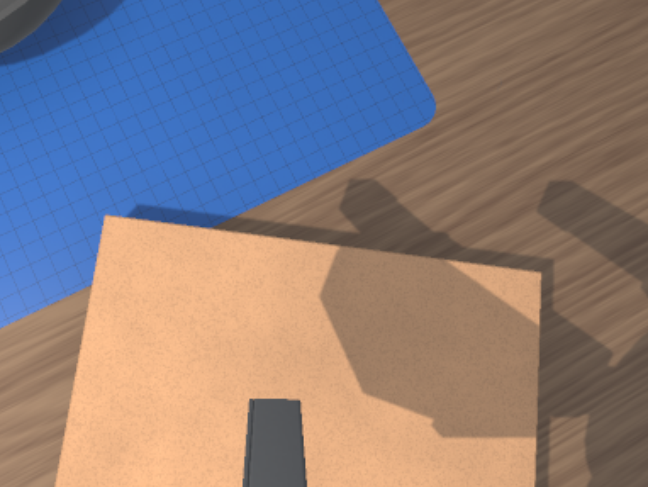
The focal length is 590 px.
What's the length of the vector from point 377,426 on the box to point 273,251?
~8.3 centimetres
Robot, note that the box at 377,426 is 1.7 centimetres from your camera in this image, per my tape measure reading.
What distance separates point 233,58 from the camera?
~29.1 centimetres
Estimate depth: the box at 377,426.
I think there's been a mix-up: it looks like 24.5 centimetres, not 1.7 centimetres.
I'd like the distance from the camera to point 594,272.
~29.7 centimetres
